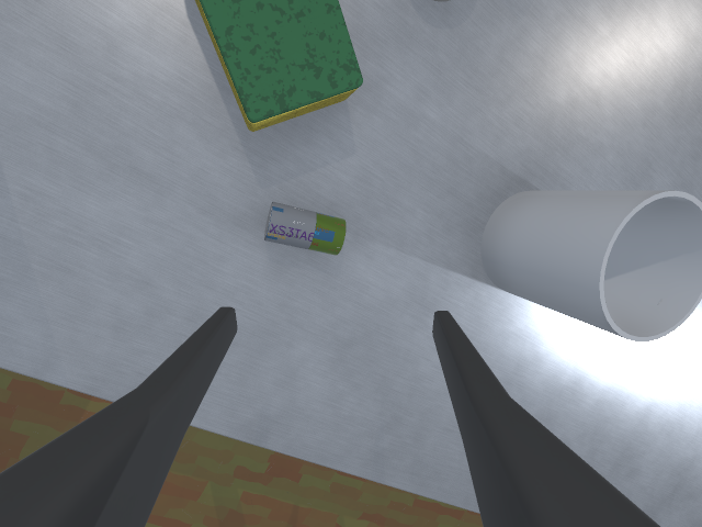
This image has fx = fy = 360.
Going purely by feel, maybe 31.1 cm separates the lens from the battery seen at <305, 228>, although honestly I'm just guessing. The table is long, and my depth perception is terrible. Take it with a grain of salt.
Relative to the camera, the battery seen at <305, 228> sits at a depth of 23.3 cm.
